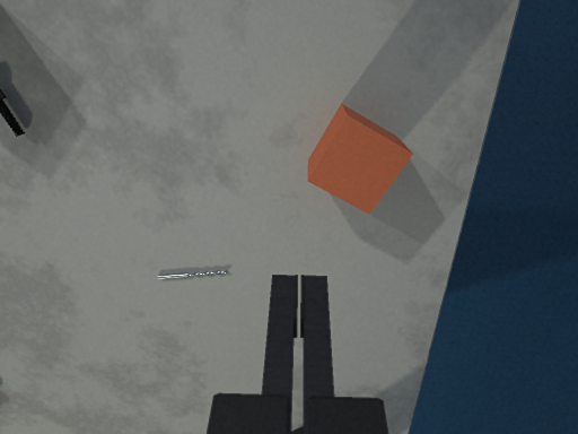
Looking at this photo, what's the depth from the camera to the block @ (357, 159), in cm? 18.7 centimeters.
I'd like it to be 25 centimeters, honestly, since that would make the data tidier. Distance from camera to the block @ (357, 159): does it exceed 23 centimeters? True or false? False.
